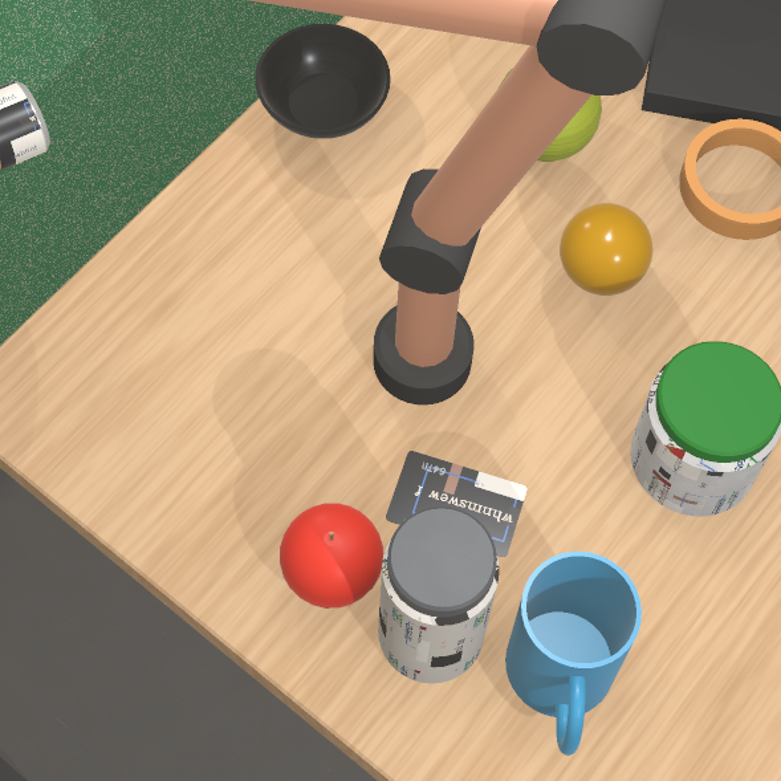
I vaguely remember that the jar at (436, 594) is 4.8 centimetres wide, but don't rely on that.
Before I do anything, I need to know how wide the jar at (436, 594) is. Around 6.6 centimetres.
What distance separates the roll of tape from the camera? Around 130.5 centimetres.
